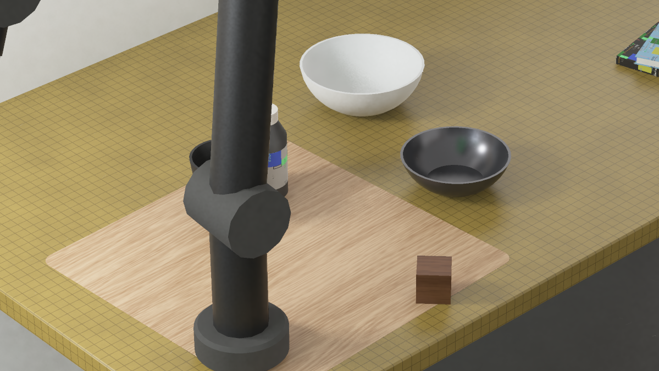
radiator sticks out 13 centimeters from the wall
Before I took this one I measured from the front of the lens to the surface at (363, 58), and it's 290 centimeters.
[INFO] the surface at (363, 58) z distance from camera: 290 centimeters.
